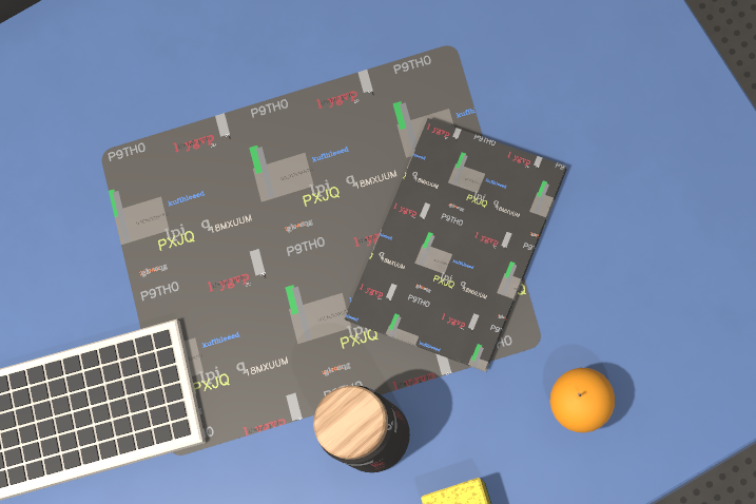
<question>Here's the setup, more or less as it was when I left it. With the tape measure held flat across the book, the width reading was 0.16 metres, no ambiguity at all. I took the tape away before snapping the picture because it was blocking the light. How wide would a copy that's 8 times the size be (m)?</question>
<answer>1.28 metres</answer>
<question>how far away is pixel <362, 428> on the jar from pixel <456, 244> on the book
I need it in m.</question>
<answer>about 0.24 metres</answer>
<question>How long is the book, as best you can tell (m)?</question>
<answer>about 0.23 metres</answer>
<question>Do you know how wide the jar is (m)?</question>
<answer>about 0.07 metres</answer>
